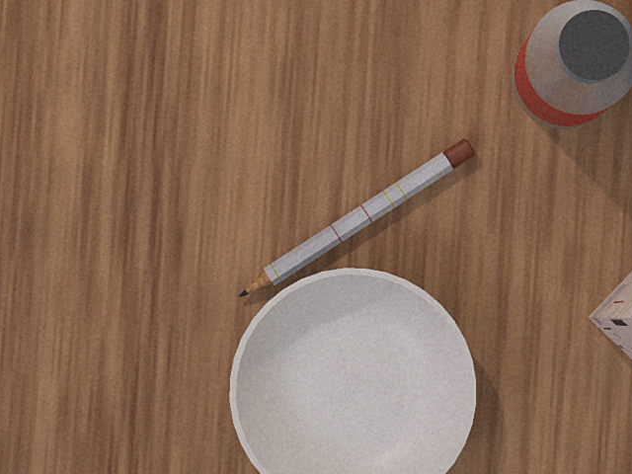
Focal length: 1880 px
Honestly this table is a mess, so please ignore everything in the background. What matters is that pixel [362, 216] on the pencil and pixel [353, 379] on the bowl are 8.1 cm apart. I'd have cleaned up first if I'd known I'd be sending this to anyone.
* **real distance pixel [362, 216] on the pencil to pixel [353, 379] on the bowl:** 8.1 cm
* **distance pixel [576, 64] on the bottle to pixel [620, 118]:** 12.1 cm
